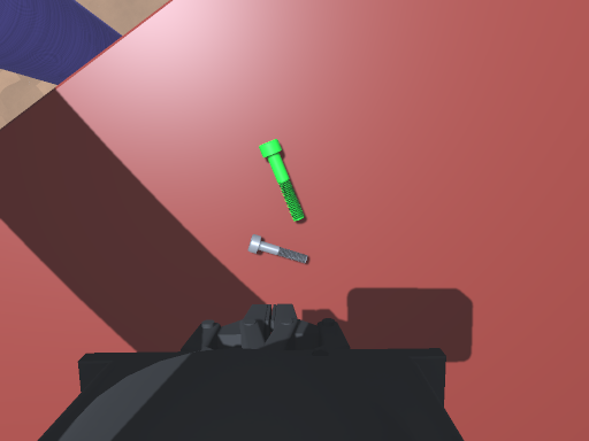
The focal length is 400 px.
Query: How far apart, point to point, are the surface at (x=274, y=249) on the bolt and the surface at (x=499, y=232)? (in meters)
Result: Roughly 0.15 meters
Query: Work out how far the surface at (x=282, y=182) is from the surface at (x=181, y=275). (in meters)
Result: Roughly 0.089 meters
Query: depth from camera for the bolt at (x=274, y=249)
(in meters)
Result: Roughly 0.252 meters
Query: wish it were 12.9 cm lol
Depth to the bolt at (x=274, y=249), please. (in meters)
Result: Roughly 0.252 meters
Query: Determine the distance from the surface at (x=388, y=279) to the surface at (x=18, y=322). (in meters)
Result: Roughly 0.241 meters
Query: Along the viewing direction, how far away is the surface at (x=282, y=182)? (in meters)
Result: Roughly 0.243 meters
